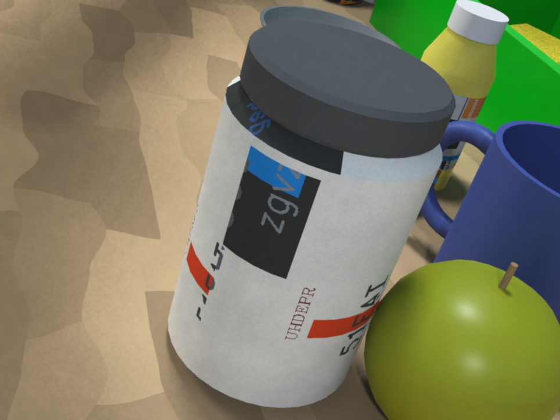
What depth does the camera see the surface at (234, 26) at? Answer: It's about 591 mm away.
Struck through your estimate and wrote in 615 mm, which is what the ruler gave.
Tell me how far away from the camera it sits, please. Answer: From what you told me, 615 mm.
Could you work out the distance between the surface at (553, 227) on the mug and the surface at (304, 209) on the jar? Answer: 123 mm
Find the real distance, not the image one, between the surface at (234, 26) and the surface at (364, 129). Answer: It comes to 426 mm.
